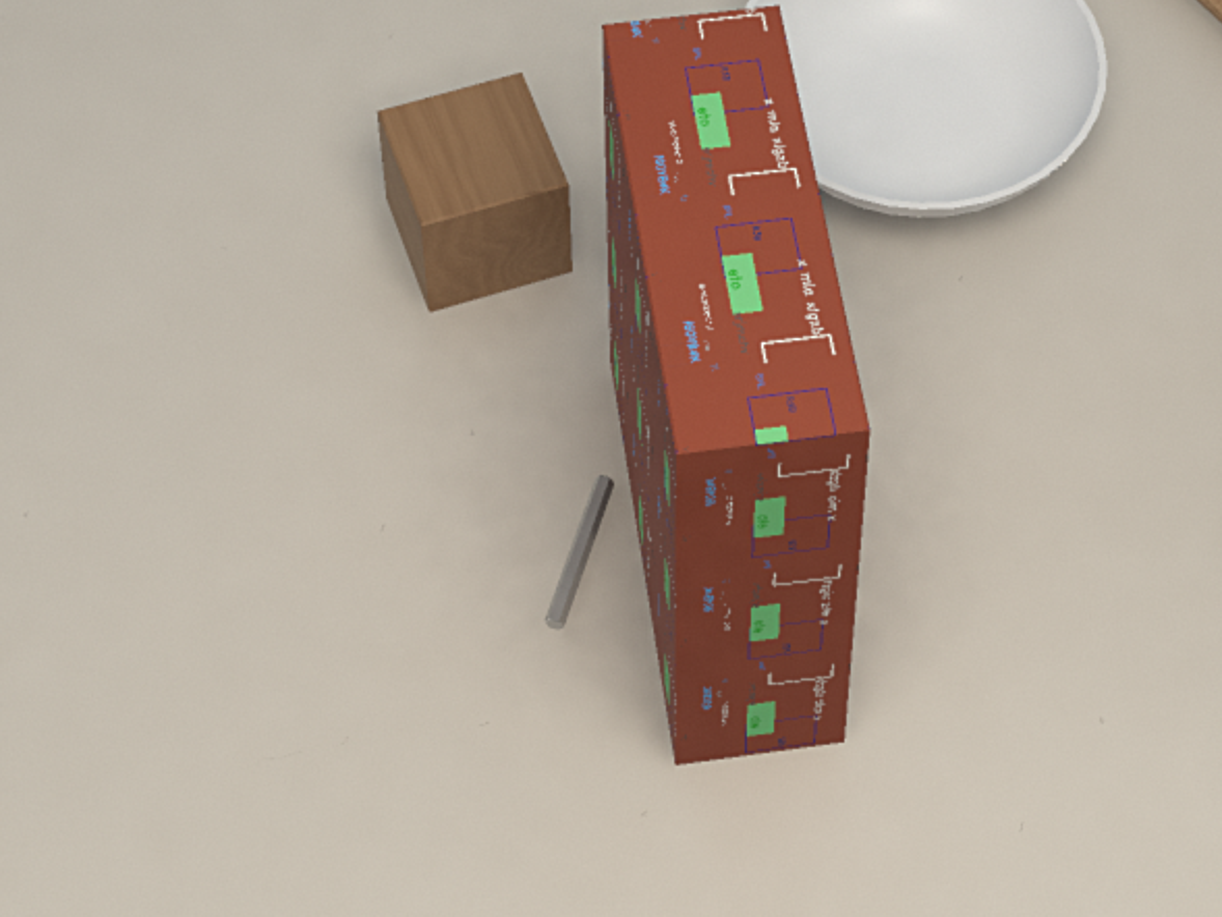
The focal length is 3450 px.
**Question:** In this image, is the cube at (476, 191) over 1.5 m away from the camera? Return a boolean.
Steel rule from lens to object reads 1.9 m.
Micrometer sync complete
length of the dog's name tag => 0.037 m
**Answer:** true

